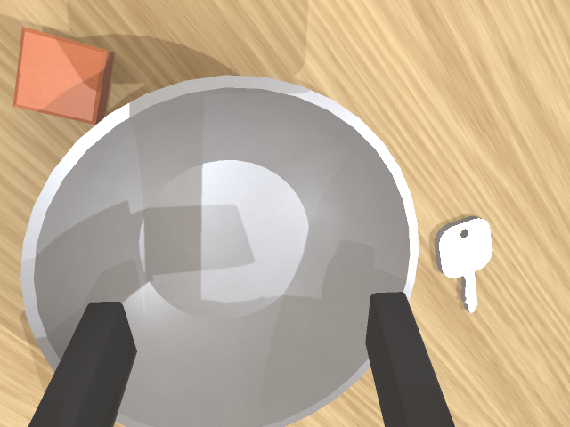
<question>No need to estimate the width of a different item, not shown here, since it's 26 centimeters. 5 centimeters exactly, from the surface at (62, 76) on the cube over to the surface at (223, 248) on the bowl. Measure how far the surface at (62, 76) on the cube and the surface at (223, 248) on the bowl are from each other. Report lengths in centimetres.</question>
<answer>You said it's 5 centimeters.</answer>
